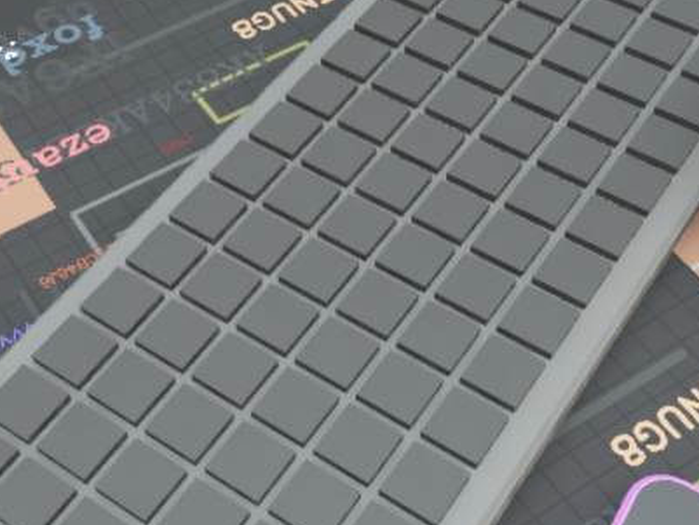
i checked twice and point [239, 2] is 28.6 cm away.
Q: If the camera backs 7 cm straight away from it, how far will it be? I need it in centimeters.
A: 35.6
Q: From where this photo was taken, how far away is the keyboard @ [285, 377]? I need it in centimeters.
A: 20.5
